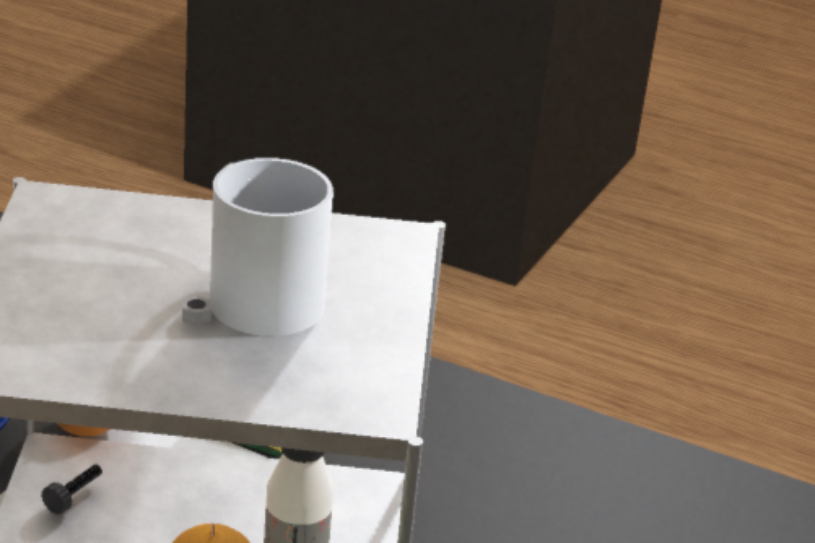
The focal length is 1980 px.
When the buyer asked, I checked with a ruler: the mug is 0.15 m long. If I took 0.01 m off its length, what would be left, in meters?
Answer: 0.14
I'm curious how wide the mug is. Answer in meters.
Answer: 0.09
